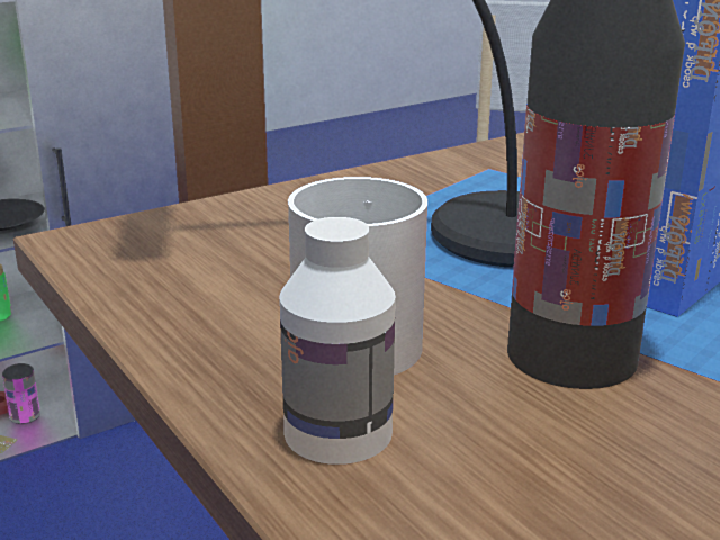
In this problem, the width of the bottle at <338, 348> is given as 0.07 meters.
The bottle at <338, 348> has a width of 0.07 meters.
